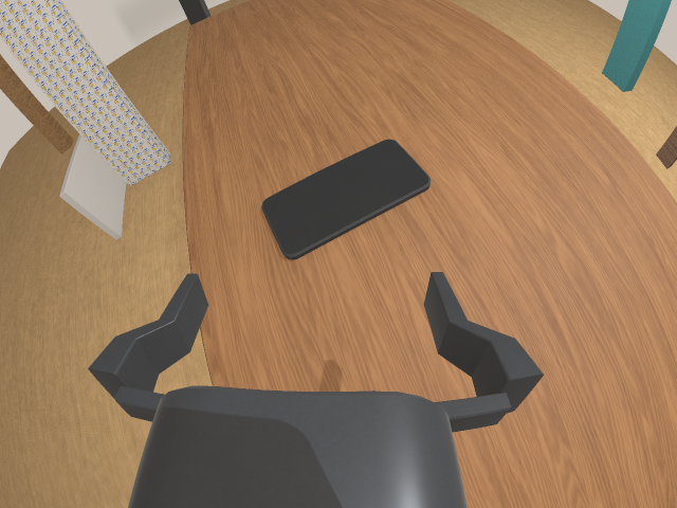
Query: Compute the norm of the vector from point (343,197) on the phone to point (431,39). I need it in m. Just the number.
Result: 0.342
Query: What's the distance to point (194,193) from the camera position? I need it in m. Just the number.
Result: 0.323
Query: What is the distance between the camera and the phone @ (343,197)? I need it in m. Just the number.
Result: 0.277
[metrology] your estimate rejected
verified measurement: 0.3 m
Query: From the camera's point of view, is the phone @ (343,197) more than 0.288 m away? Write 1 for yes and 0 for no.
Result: 1
